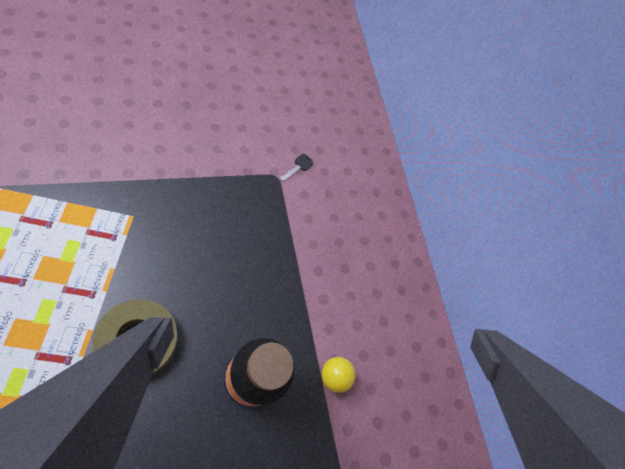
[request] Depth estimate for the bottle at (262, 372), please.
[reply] Close to 260 millimetres.
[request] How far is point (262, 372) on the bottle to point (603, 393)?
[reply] The distance is about 1587 millimetres.
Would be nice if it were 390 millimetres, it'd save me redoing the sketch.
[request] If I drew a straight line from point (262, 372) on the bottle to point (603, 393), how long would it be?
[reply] My estimate is 1587 millimetres.
